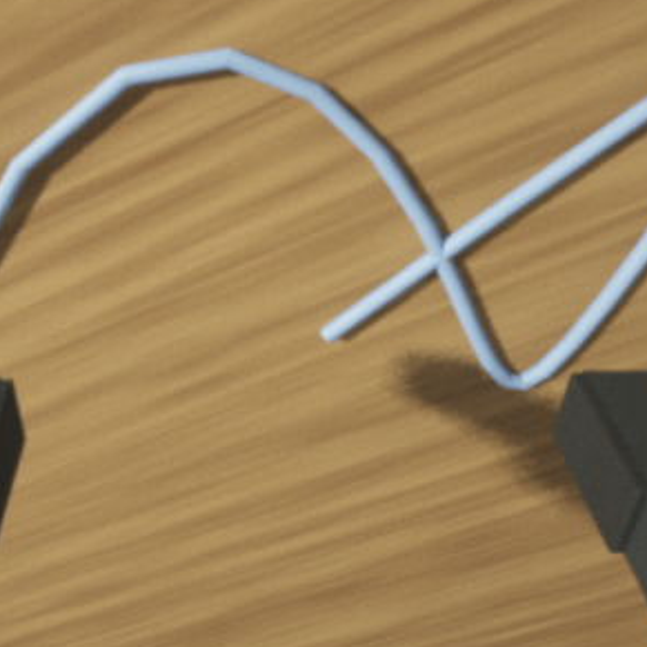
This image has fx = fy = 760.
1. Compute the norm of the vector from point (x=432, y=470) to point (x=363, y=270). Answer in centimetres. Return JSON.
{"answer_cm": 8.1}
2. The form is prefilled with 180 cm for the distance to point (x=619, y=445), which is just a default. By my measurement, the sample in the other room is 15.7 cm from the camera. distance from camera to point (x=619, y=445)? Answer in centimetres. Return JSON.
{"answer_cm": 11.9}
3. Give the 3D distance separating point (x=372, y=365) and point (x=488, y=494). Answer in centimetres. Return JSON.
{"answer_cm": 6.9}
